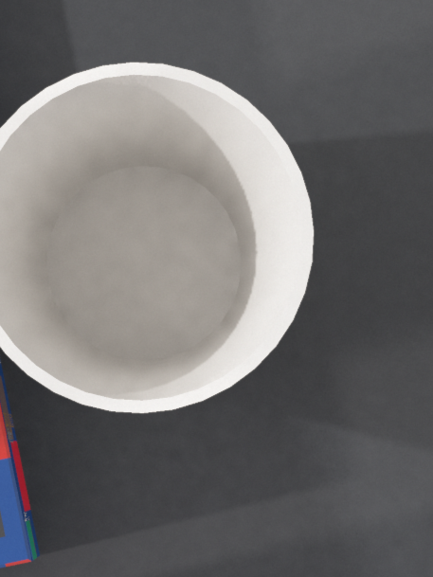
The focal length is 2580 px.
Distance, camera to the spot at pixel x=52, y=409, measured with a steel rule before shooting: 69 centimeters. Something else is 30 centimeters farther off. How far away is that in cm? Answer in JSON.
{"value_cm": 99}
